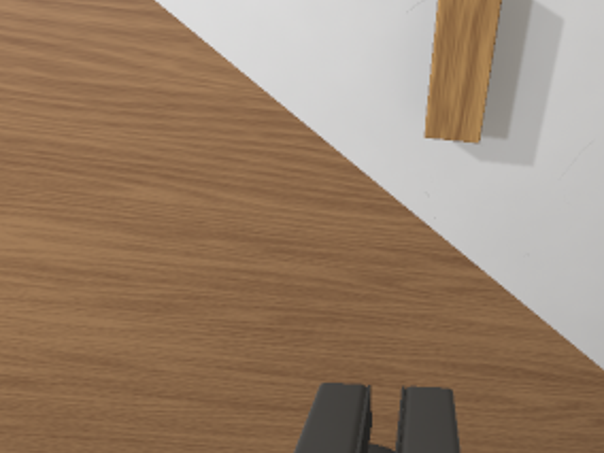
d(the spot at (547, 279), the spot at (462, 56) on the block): 17.7 cm
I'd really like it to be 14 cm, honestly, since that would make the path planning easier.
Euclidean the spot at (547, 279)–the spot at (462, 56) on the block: 17.7 cm
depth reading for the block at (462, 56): 32.7 cm
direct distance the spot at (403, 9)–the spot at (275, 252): 18.5 cm
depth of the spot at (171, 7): 37.1 cm
